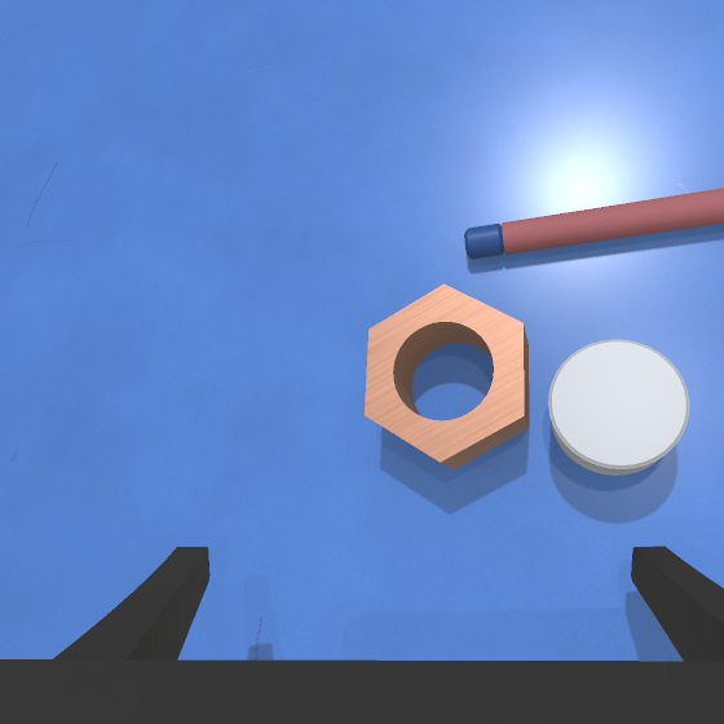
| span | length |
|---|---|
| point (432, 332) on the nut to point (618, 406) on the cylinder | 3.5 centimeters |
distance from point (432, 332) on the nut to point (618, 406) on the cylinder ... 3.5 centimeters.
